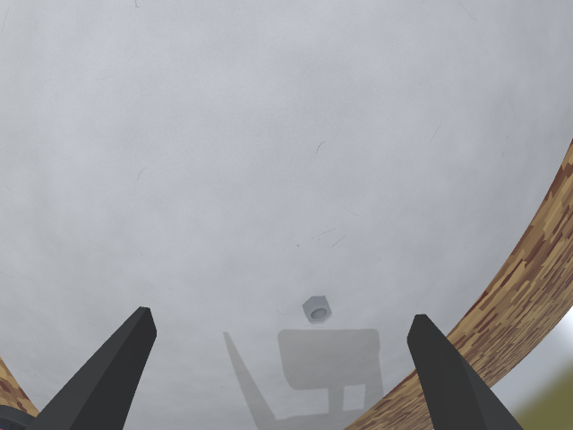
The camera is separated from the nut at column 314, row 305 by 7 inches.
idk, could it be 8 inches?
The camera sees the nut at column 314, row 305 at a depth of 7 inches.
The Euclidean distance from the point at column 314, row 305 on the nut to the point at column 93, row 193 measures 5 inches.
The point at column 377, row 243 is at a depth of 7 inches.
